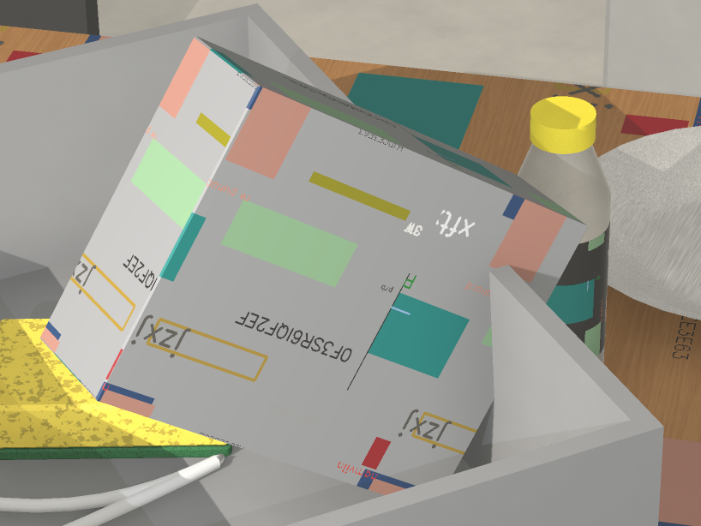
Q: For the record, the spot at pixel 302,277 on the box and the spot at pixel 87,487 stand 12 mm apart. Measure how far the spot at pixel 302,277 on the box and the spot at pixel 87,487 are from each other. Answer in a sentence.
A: It looks closer to 178 mm, so I'd double-check that 12 mm.
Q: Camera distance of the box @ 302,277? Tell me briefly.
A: About 1165 mm from the camera.
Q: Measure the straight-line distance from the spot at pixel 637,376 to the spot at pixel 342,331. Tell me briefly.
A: I'd say 217 mm.
